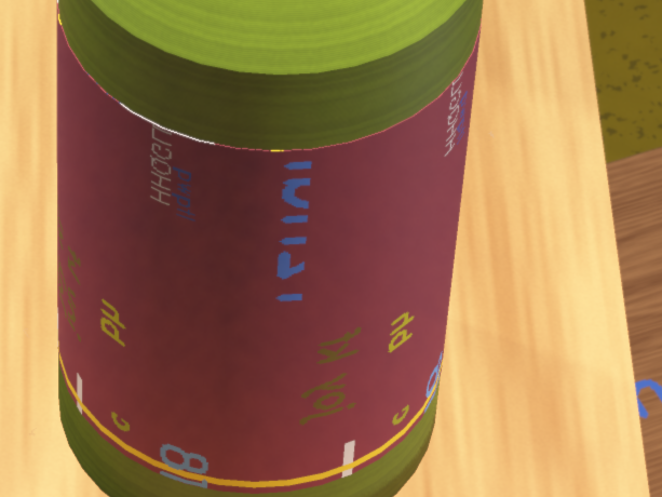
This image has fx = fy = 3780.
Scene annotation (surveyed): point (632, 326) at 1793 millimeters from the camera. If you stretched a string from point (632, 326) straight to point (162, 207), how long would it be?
1028 millimeters
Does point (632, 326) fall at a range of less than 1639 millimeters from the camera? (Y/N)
N
